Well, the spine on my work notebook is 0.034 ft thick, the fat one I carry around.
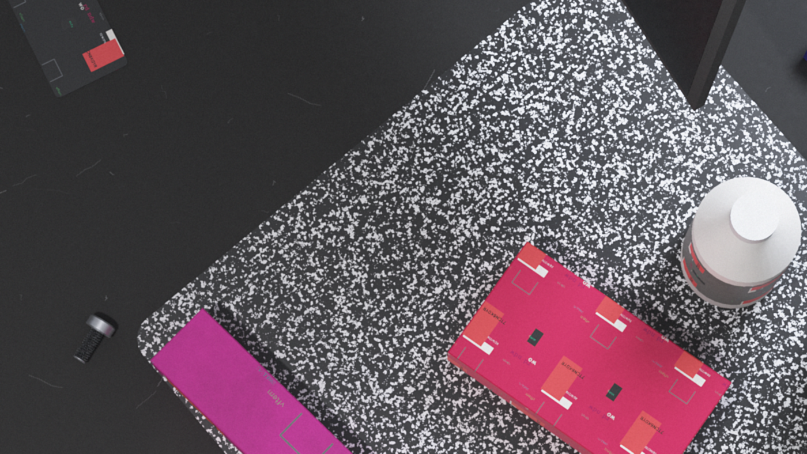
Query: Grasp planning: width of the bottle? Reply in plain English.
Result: Maybe 0.2 ft.
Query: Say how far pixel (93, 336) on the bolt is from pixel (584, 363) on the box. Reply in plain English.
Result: ~1.1 ft
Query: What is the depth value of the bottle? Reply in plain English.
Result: Close to 6.3 ft.
